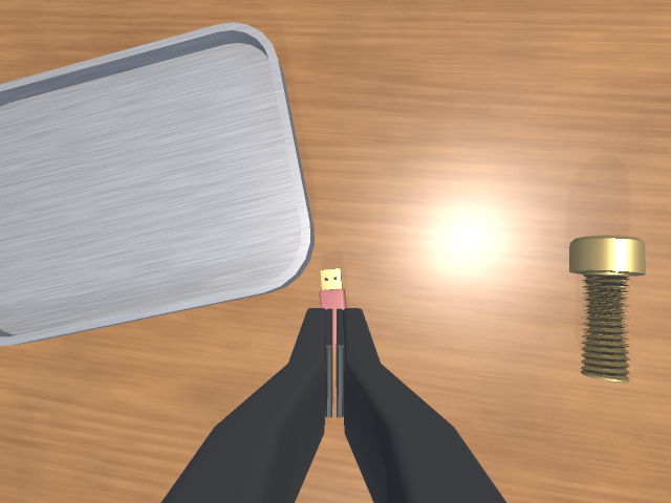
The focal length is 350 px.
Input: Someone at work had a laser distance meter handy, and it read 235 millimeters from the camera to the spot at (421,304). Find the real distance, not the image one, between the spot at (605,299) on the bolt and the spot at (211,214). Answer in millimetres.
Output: About 258 millimeters
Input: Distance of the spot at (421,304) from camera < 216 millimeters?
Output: No
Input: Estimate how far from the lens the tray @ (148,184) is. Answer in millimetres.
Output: About 263 millimeters
